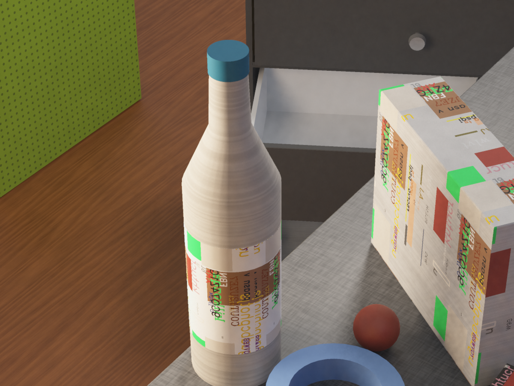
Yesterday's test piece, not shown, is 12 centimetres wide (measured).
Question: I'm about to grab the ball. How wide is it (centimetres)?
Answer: ~4 centimetres

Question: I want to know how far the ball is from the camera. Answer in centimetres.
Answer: ~111 centimetres

